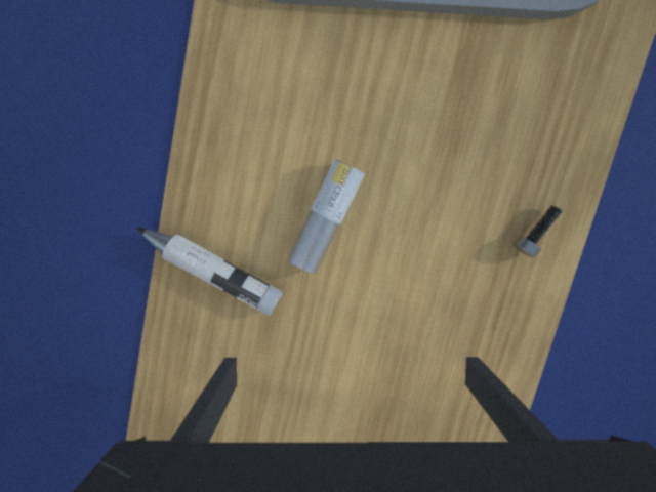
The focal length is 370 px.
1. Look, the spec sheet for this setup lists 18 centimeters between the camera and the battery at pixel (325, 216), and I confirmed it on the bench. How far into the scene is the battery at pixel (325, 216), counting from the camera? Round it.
18 centimeters.
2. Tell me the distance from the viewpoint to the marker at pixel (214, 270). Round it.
19 centimeters.
